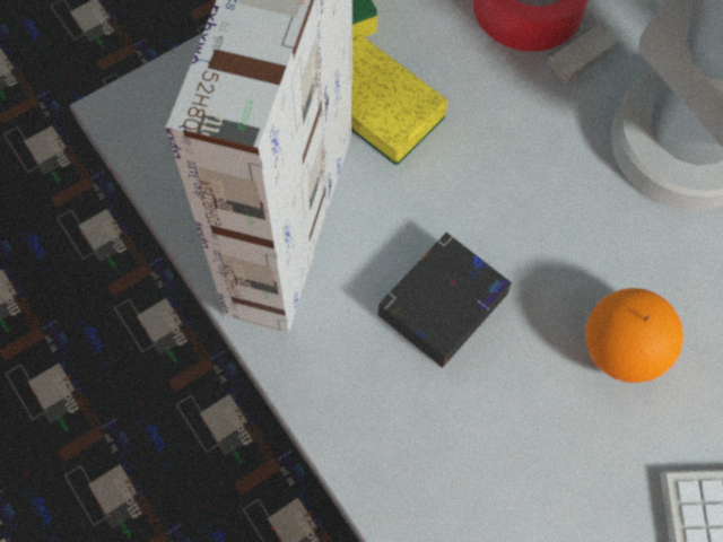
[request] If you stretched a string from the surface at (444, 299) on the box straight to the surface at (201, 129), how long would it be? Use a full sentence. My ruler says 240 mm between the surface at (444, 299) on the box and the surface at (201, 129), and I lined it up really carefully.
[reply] Between the surface at (444, 299) on the box and the surface at (201, 129), the distance is 240 mm.
